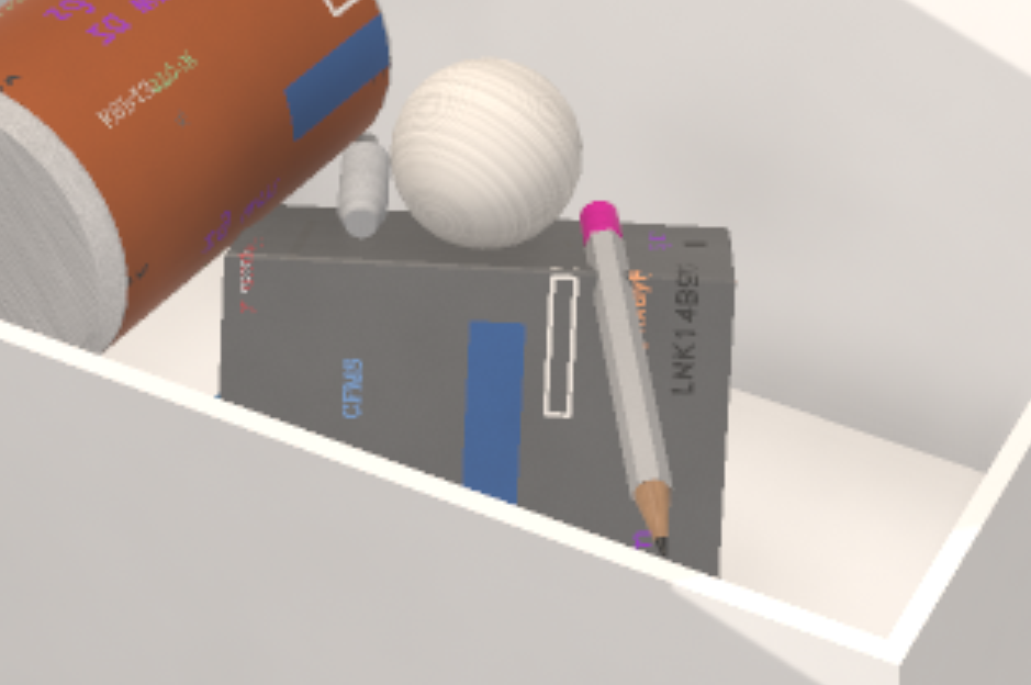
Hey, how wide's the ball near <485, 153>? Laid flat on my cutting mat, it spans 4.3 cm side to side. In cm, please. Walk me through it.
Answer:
Real size = 4.3 cm (as stated)
No estimate is needed, so the answer is 4.3 cm.
